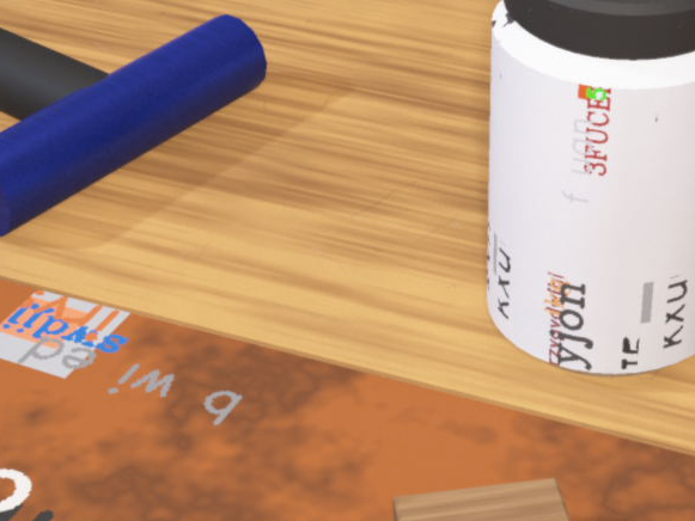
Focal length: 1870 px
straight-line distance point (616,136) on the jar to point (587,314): 2.1 inches
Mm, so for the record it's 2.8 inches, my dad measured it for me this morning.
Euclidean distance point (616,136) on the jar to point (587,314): 2.8 inches
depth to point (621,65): 22.7 inches
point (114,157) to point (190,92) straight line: 1.8 inches
